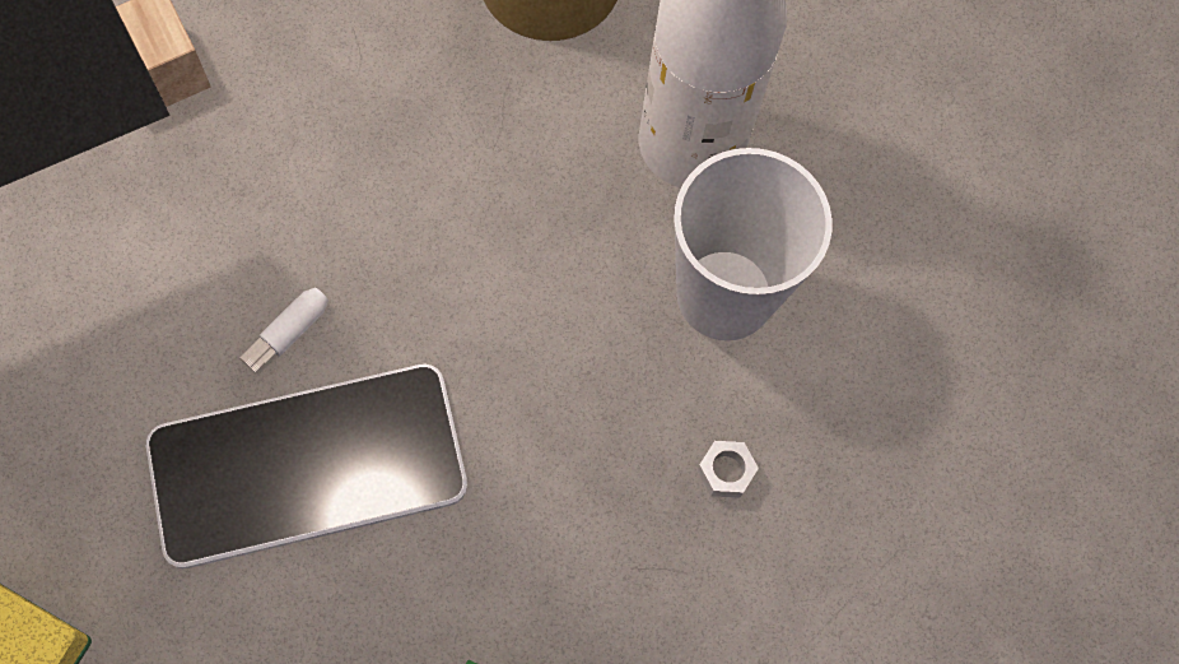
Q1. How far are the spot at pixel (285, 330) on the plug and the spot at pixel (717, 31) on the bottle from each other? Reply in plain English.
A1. 272 millimeters or so.

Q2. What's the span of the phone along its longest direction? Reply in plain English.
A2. Roughly 155 millimeters at its longest.

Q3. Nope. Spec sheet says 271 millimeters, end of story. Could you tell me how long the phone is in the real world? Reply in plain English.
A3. 271 millimeters end to end.

